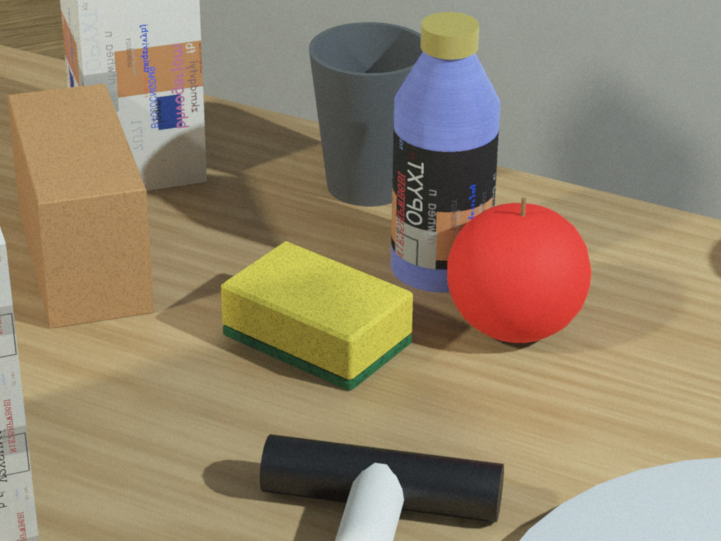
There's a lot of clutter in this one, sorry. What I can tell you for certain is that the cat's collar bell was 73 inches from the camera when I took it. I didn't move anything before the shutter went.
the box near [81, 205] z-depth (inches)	37
